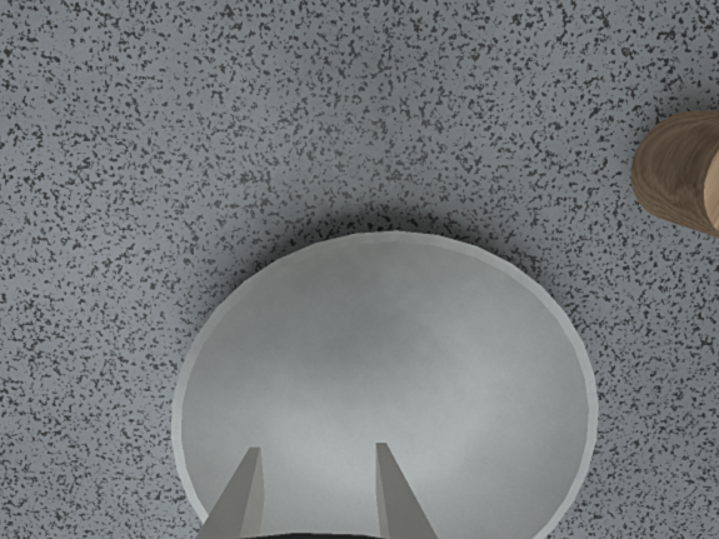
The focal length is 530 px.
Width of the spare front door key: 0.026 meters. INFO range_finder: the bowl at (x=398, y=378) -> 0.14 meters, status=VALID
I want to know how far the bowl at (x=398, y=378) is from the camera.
0.14 meters.
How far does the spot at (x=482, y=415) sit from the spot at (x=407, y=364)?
0.025 meters.
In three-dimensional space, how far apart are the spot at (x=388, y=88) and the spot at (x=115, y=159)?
0.066 meters.
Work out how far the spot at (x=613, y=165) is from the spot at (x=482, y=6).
0.049 meters.
